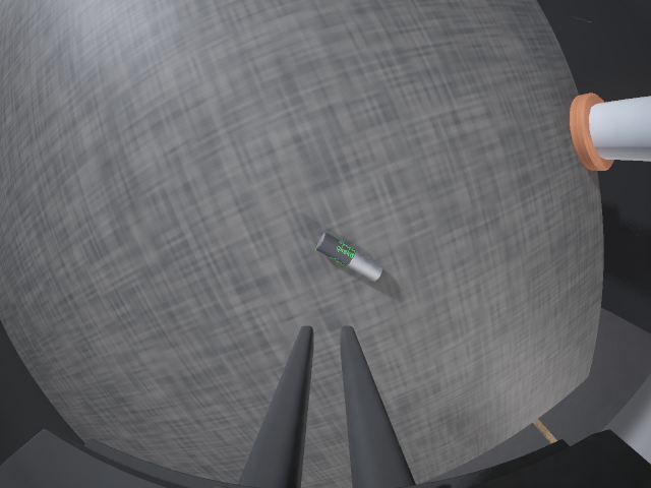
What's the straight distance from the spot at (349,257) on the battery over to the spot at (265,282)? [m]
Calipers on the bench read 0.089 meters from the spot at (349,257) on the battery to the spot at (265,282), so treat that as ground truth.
Straight line: 0.089 meters.
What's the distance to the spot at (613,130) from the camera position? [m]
The camera is 0.198 meters from the spot at (613,130).
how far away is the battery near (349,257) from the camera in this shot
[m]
0.26 meters from the camera.
